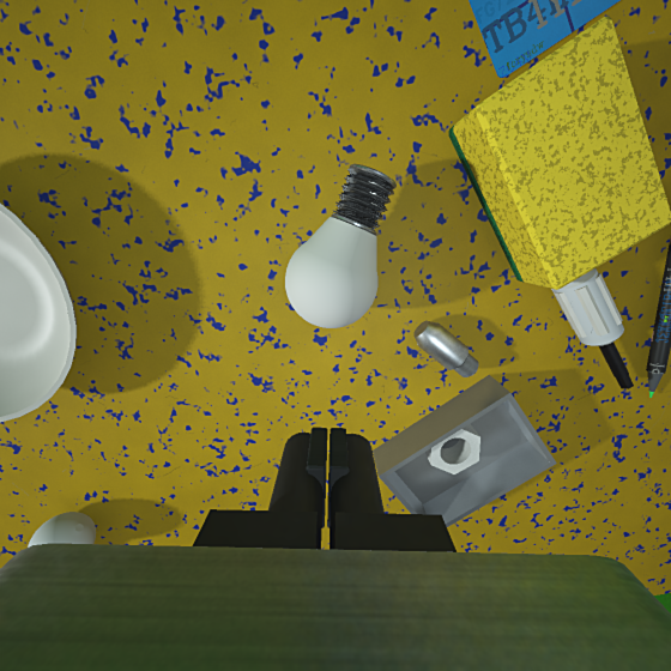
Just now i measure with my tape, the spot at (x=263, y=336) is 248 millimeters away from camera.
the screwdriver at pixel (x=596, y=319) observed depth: 224 millimeters
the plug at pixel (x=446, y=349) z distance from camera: 232 millimeters
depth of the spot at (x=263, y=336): 248 millimeters
